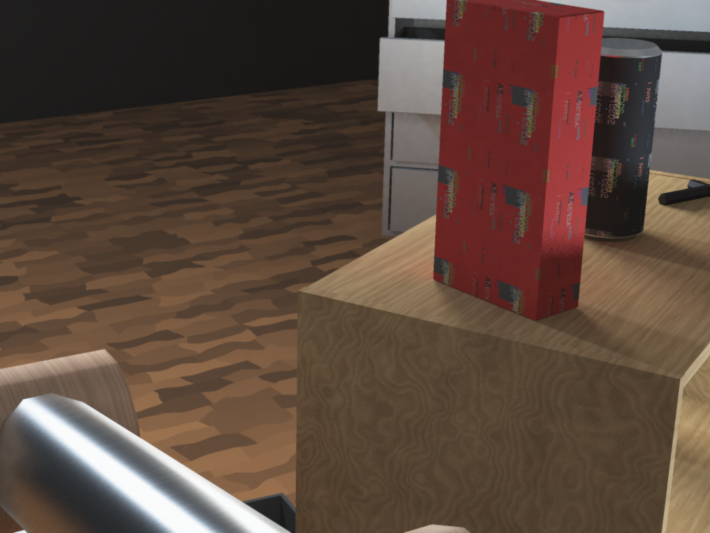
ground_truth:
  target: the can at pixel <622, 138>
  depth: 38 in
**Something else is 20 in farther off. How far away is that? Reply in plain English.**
Going by the figure you gave, it's 58 in.

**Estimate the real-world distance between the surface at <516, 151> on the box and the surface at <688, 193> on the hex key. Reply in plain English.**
It comes to 13.3 in.

